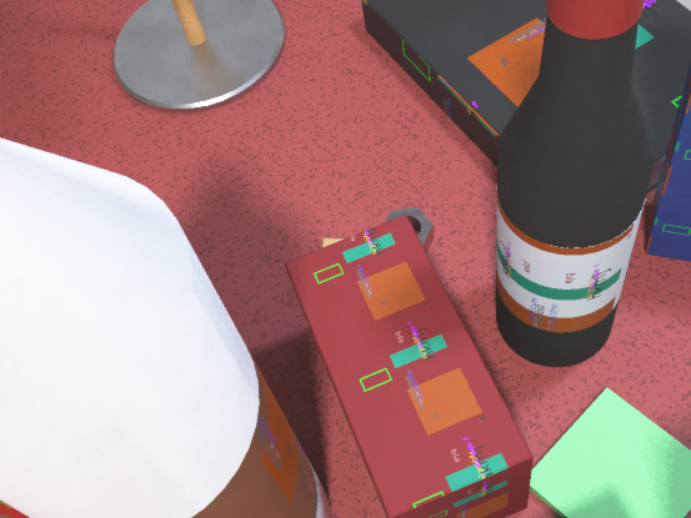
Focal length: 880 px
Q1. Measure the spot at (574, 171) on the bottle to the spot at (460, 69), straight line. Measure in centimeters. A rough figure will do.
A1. 22 cm

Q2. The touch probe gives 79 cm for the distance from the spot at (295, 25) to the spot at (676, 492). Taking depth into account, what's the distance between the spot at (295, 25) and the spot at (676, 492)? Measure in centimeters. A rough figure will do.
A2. 79 cm

